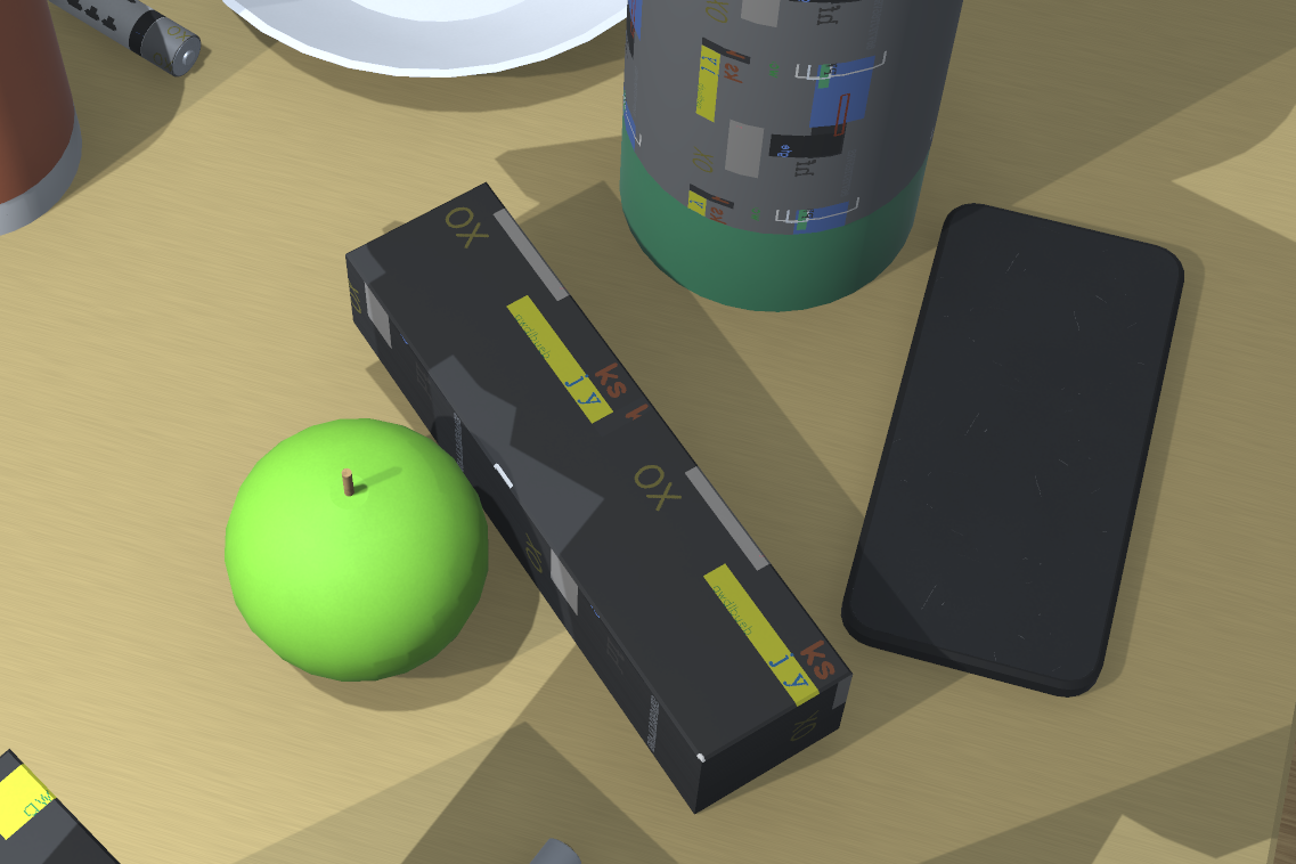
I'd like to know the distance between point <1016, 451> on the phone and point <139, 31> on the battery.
0.289 m.
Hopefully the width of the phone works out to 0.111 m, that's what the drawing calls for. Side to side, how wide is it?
0.069 m.
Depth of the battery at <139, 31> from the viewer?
0.782 m.
